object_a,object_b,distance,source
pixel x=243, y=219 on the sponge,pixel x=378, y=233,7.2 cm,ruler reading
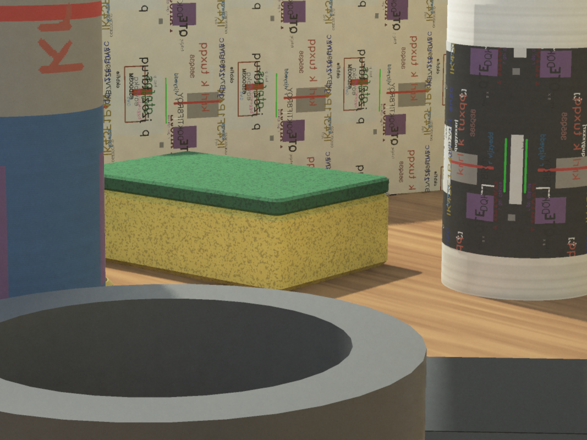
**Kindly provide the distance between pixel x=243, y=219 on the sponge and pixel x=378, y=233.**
7.2 cm

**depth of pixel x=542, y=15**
64.1 cm

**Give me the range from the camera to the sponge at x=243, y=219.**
67.3 cm

